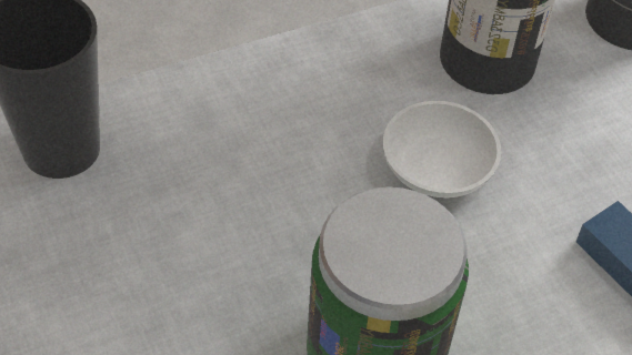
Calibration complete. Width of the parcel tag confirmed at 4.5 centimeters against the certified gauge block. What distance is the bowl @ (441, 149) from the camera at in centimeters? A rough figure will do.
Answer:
79
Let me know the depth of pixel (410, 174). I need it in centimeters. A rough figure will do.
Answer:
78
